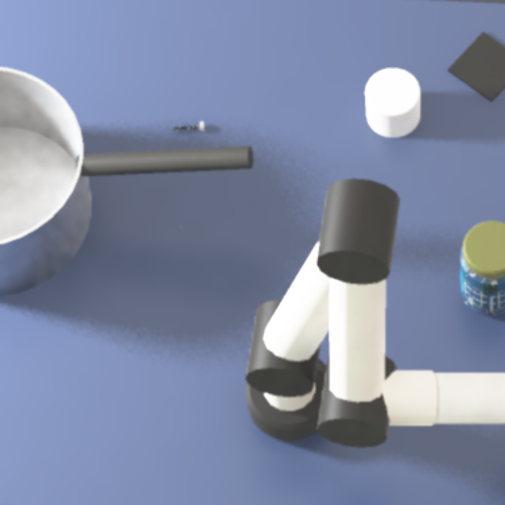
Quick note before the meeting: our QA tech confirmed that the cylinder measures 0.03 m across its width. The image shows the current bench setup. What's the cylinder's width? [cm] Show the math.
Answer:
Physical size ≈ 3.0 cm (from the question)
There's nothing to calculate: the width is 3.0 cm.
